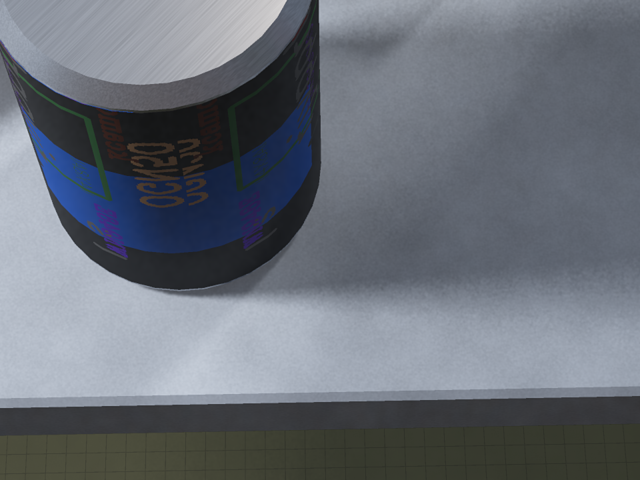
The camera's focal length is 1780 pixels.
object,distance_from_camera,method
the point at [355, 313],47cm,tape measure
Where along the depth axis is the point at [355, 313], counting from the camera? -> 47cm
